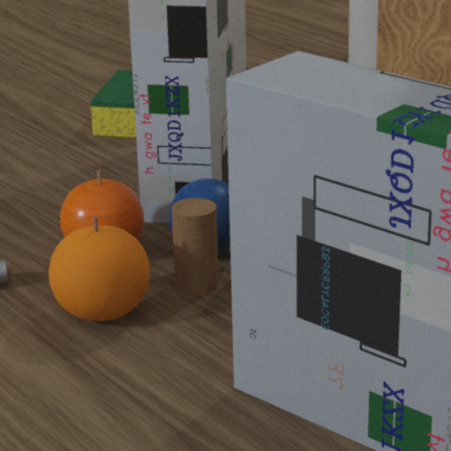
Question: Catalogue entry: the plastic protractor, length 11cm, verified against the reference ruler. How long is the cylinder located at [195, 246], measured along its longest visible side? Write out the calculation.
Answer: Depth ~ 85.7 cm
Edge pixels: (193, 198), (196, 294)
Size in the image = sqrt((196 - 193)**2 + (294 - 198)**2) = 96 px
Focal length ~ 1250 px
Real size = depth * size in the image / focal length = 85.7 * 96 / 1250 = 6.6 cm
